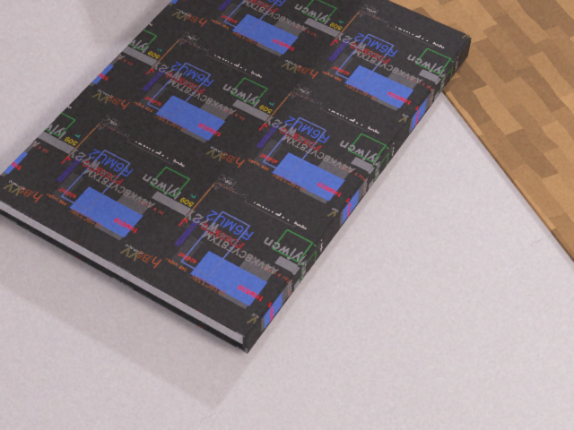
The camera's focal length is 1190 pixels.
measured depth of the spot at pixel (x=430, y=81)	0.504 m.
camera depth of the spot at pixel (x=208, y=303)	0.438 m.
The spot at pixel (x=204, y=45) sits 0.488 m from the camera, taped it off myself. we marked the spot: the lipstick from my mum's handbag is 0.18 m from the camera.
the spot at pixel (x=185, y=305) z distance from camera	0.421 m.
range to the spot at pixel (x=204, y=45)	0.488 m.
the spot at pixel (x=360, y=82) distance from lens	0.477 m.
